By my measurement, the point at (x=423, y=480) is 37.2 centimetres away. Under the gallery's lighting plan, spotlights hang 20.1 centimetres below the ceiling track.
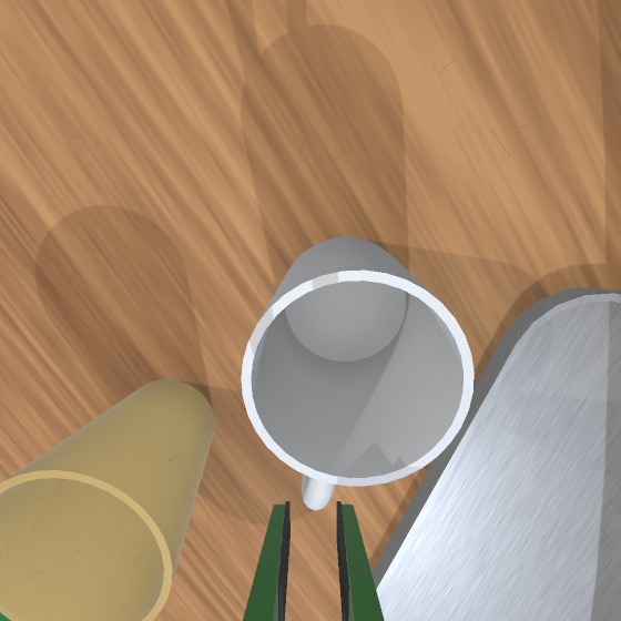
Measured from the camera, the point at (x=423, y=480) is 37.2 centimetres away.
